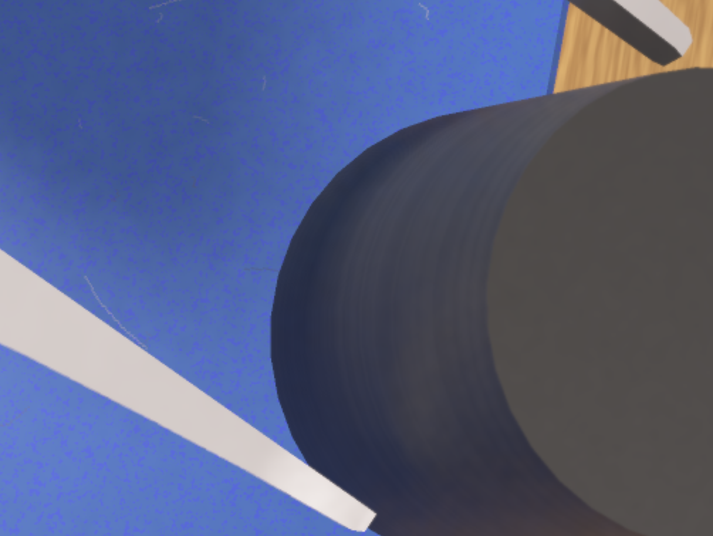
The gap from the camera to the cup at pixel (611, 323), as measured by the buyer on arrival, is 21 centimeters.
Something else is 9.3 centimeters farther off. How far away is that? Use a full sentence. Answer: That would be 30.3 centimeters.
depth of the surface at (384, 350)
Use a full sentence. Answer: The depth of the surface at (384, 350) is 24.9 centimeters.
